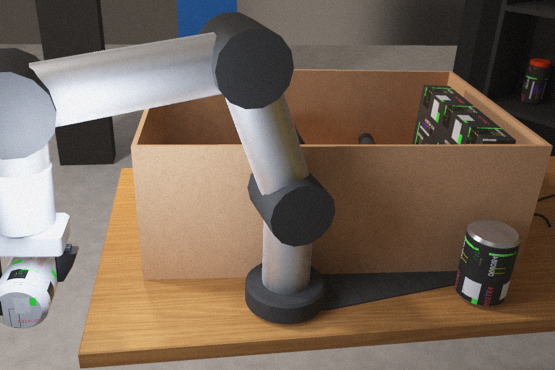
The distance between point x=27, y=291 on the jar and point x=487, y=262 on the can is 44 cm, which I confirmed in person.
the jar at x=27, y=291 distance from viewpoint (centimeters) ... 45
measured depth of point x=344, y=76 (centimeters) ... 85
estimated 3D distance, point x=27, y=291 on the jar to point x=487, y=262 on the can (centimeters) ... 44
